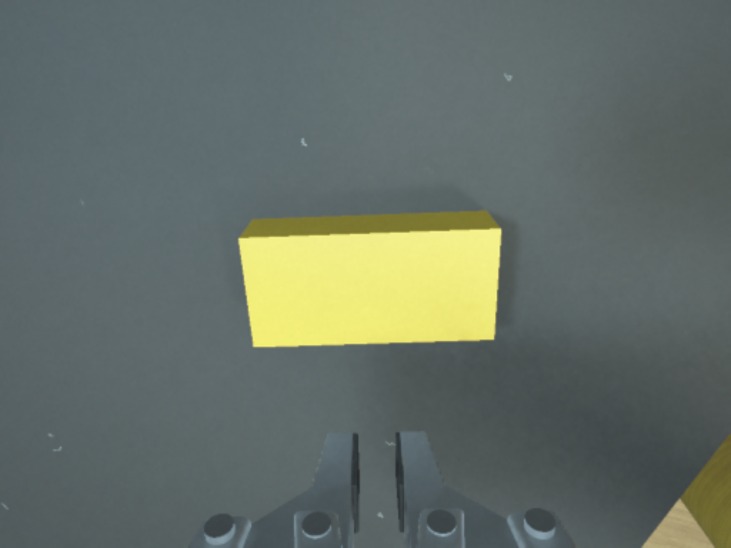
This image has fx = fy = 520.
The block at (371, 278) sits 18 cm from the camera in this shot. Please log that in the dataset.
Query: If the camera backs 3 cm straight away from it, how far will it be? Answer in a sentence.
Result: It works out to 21 cm.
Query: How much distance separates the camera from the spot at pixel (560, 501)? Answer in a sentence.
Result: It's 24.9 cm away.
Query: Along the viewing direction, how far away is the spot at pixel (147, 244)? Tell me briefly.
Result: 20 cm.
